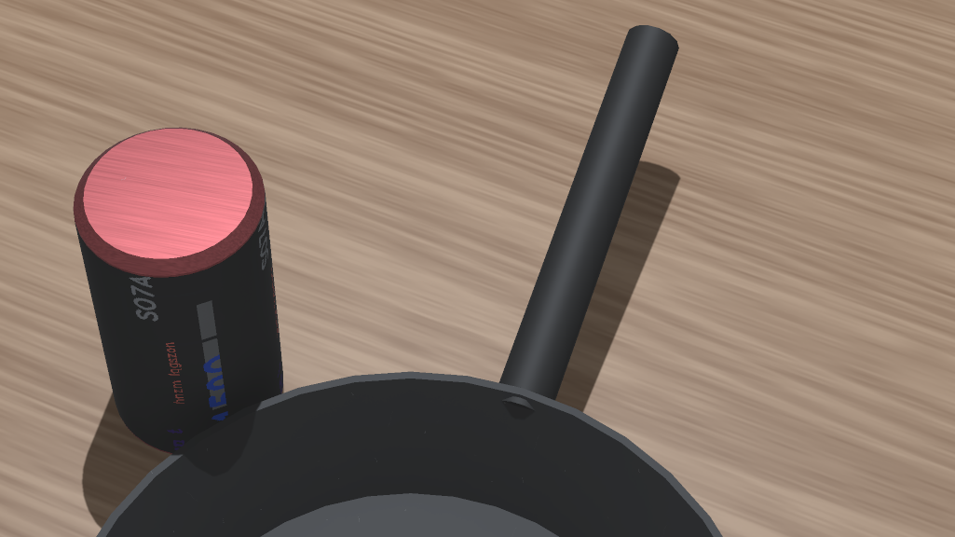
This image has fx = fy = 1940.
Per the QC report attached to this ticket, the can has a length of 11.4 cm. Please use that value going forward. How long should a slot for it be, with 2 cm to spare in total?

13.4 cm

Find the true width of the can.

6.4 cm

